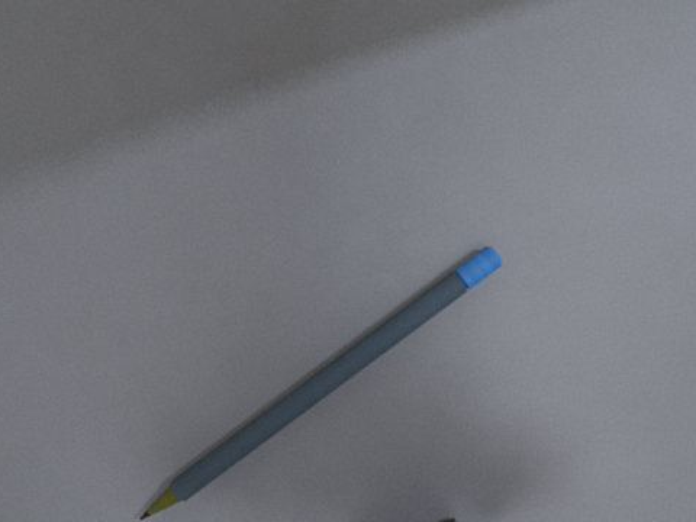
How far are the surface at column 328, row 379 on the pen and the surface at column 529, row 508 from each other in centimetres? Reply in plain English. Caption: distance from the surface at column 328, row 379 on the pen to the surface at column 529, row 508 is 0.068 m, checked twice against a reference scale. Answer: You said it's 6.8 cm.
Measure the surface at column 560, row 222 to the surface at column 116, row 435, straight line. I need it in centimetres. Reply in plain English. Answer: 14.2 cm
